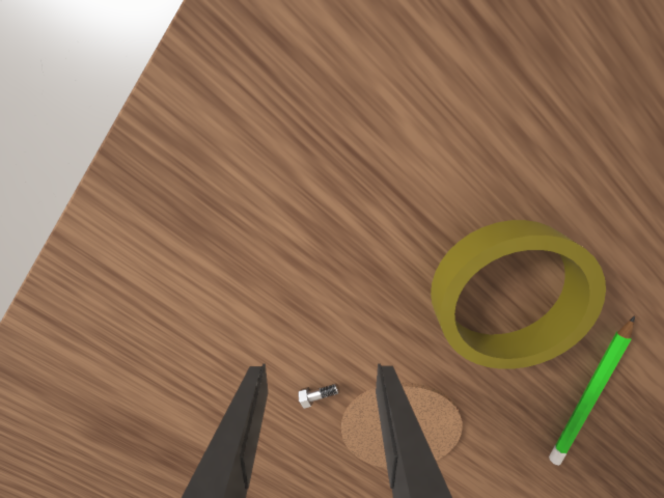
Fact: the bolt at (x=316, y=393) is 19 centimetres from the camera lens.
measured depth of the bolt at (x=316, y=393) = 19 centimetres
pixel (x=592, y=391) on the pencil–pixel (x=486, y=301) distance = 8 centimetres
